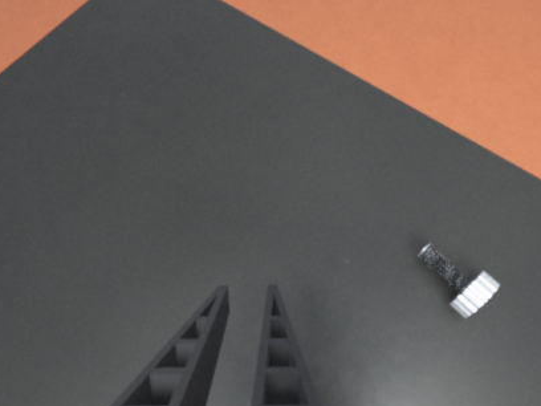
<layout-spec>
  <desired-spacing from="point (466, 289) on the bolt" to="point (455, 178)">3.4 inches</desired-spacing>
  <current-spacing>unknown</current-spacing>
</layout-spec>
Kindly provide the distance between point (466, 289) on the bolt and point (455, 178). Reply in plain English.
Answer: The straight-line distance between point (466, 289) on the bolt and point (455, 178) is 3 inches.
